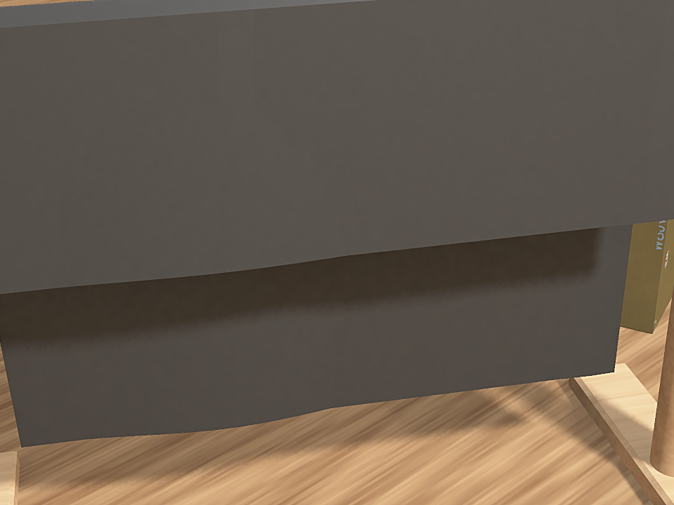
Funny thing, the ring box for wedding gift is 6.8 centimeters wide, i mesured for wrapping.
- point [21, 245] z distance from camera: 35.6 centimeters
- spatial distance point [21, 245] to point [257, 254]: 7.6 centimeters
